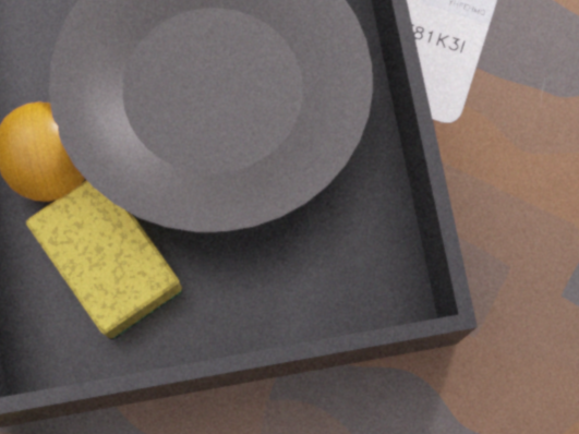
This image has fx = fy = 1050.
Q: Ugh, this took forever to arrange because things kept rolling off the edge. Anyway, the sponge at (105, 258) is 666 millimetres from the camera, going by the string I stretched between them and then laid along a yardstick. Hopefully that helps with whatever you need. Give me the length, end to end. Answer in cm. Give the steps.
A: Depth ≈ 66.6 cm, as given
Opposite edges: (63, 196), (146, 316)
Size in pixels = √((146 - 63)² + (316 - 196)²) = 146 px
Physical size = depth · size in pixels / focal length = 66.6 · 146 / 1050 = 9.3 cm
